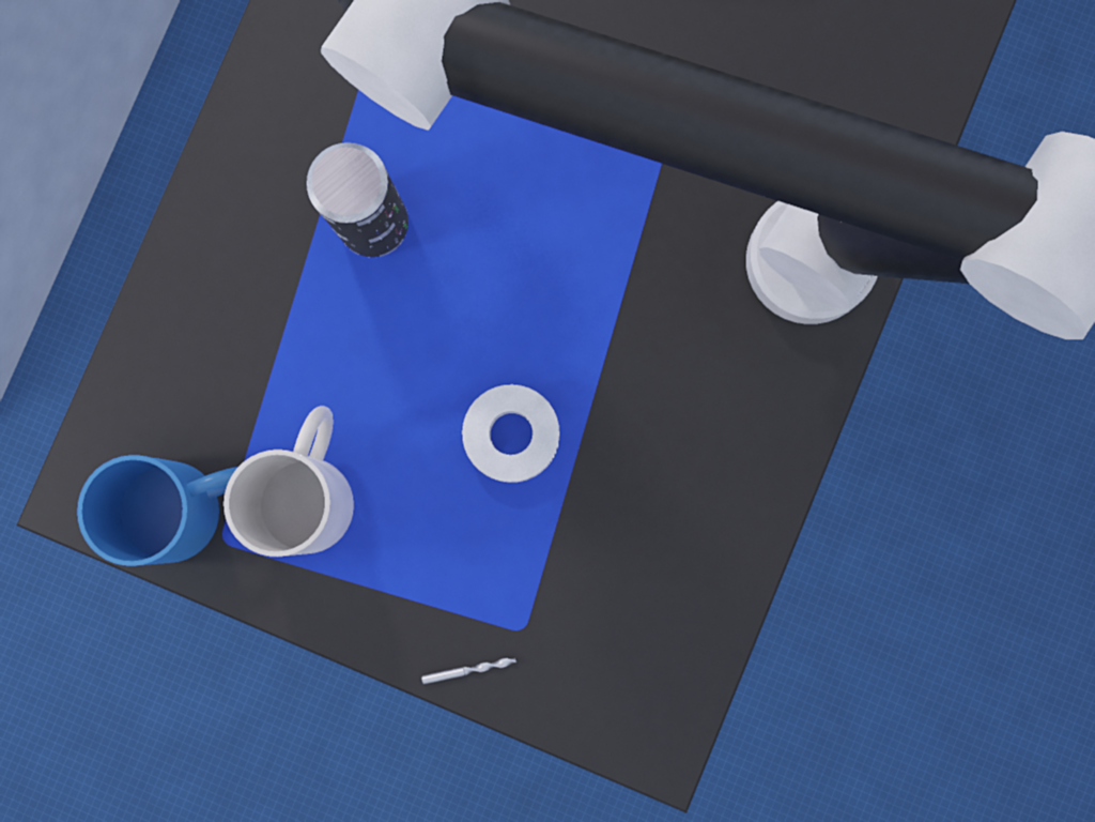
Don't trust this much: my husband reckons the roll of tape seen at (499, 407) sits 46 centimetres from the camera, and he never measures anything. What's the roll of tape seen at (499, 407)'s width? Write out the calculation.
Depth ≈ 107.6 cm
Edges: (463, 434), (558, 434)
Size in the image = 558 - 463 = 95 px
Focal length ≈ 1490 px
Actual size = depth * size in the image / focal length = 107.6 * 95 / 1490 = 6.9 cm
